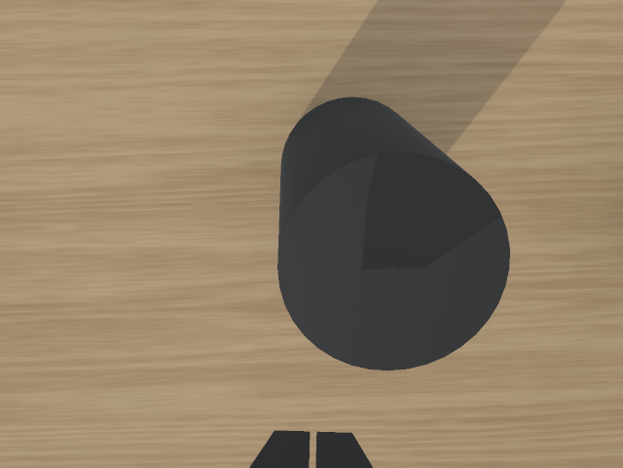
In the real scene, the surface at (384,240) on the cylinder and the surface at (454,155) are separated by 0.085 metres, point to point.
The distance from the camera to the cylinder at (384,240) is 0.11 metres.
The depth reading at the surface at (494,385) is 0.211 metres.
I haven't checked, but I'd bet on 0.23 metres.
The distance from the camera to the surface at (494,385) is 0.211 metres.
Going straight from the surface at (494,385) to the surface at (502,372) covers 0.005 metres.
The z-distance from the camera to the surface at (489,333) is 0.205 metres.
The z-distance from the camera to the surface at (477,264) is 0.112 metres.
